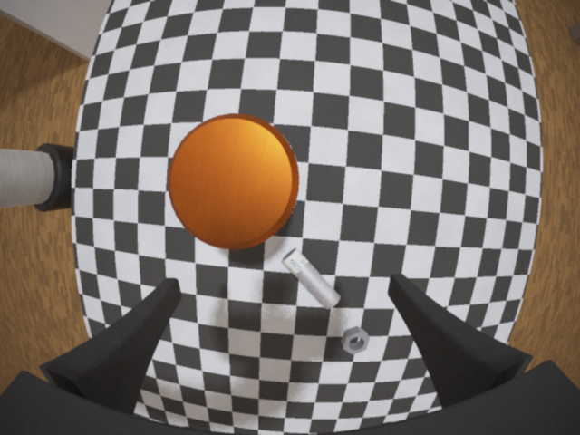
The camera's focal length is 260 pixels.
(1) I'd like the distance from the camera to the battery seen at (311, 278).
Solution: around 0.23m
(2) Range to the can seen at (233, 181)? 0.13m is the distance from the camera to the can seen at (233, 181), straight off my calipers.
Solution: 0.13m
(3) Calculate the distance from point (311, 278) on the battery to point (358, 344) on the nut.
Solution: around 0.1m
